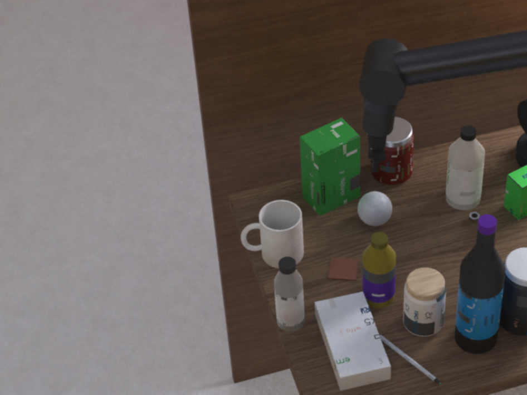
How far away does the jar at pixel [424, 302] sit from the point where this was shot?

222 cm.

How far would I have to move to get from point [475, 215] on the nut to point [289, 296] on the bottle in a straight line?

46 cm.

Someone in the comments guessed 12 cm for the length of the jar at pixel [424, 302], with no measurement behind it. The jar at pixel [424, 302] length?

13 cm.

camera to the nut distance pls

249 cm.

